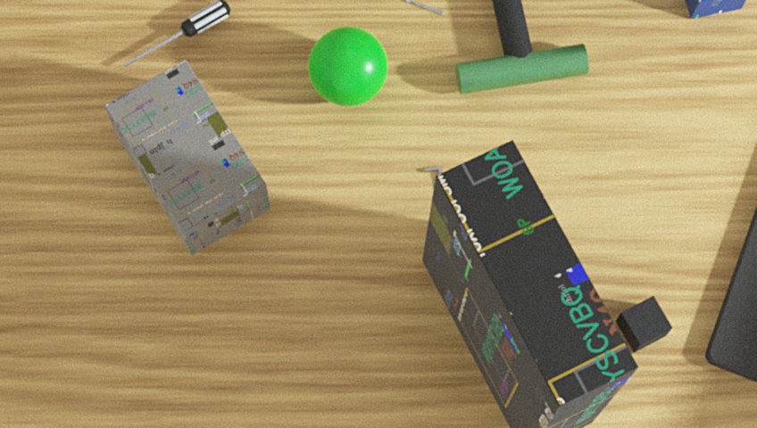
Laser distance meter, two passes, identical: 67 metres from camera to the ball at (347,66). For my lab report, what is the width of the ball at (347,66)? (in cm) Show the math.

67 metres can't be right, so I'll go by the picture.
Depth ≈ 131.2 cm
Endpoints: (320, 38), (375, 94)
Apparent size = √((375 - 320)² + (94 - 38)²) = 78 px
Focal length ≈ 1590 px
Actual size = depth × apparent size / focal length = 131.2 × 78 / 1590 = 6.4 cm
